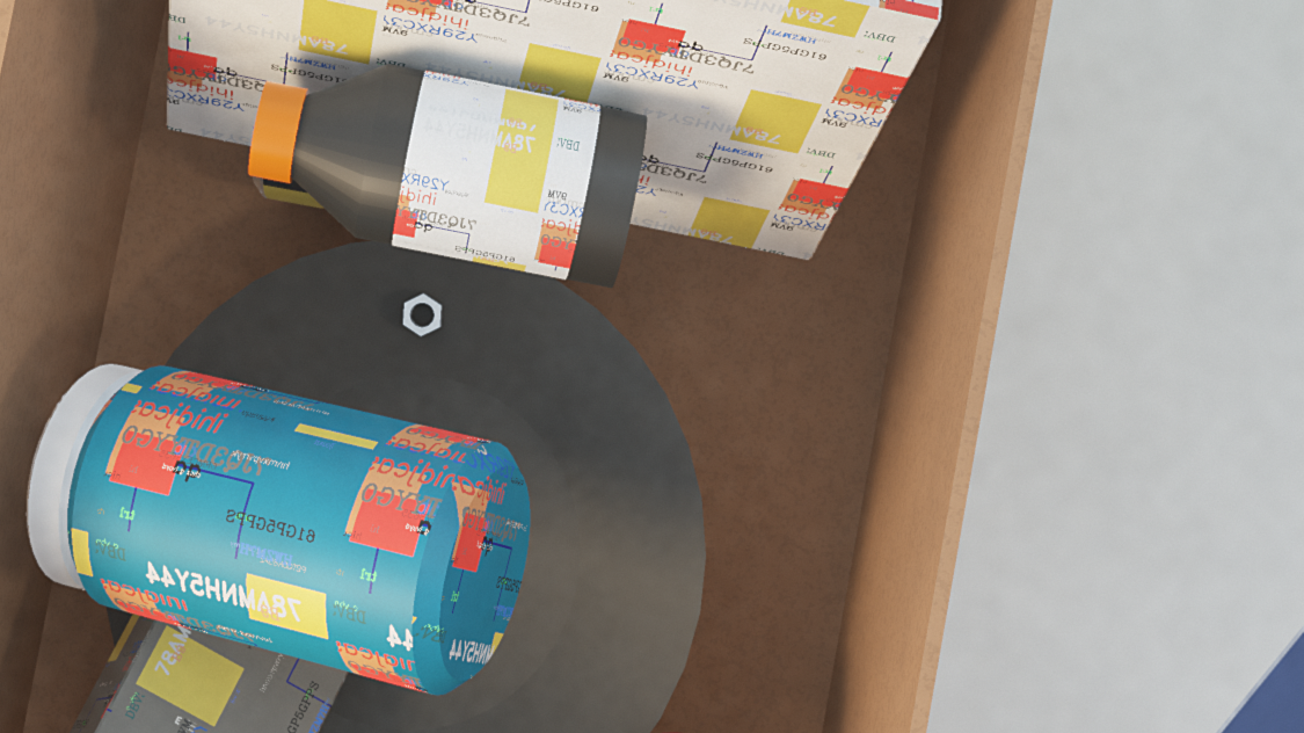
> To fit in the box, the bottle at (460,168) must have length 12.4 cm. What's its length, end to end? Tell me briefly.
around 11.9 cm
